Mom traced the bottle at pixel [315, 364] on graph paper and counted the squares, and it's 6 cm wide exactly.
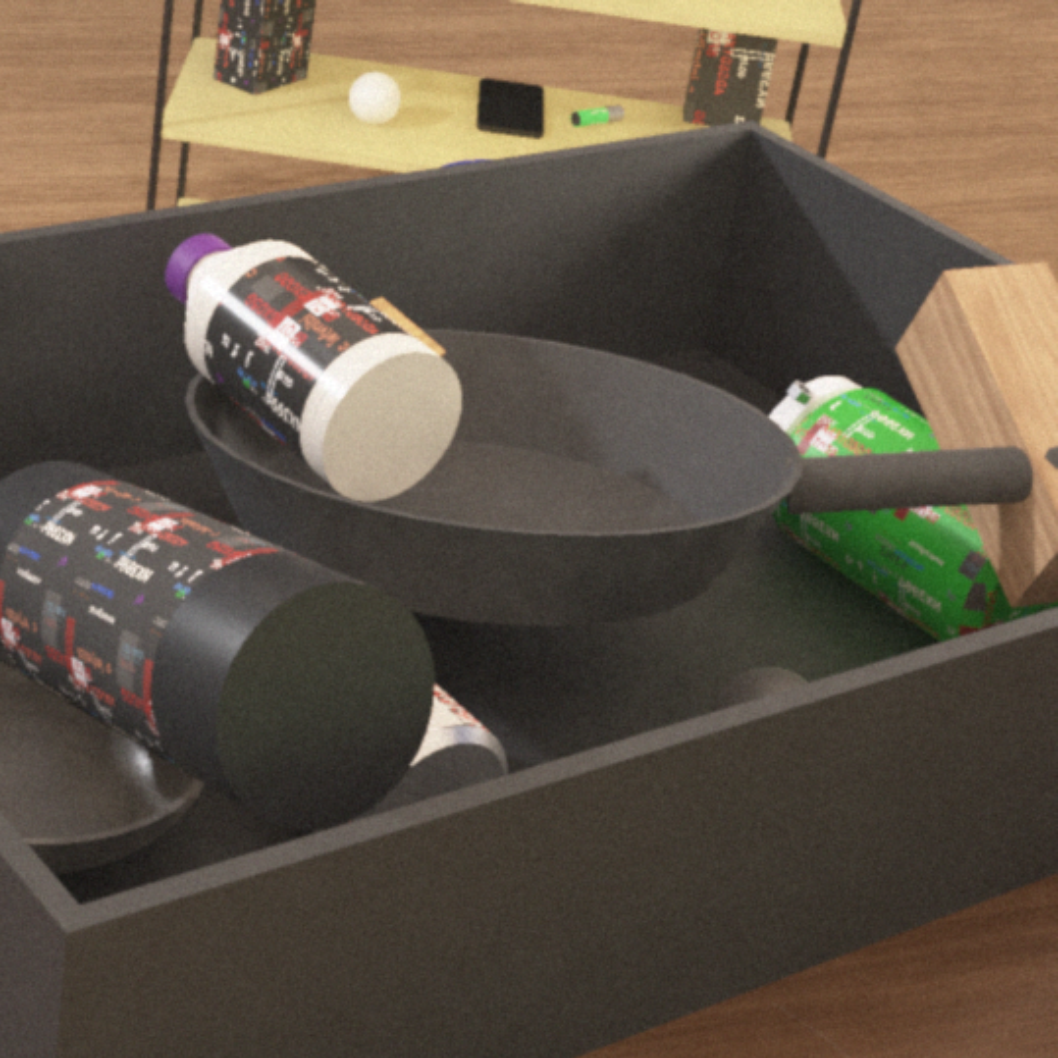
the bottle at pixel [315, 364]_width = 6 cm
